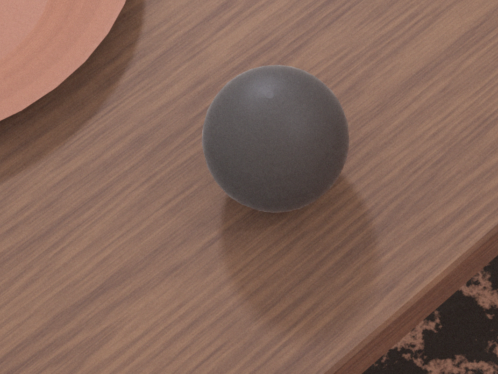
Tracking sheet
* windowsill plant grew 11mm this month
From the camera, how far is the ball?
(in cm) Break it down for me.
Physical size ≈ 6.5 cm
Edge pixels: (215, 180), (335, 96)
Size in pixels = √((335 - 215)² + (180 - 96)²) = 146 px
Focal length ≈ 1230 px
Depth = focal length × physical size / size in pixels = 1230 × 6.5 / 146 = 54.8 cm
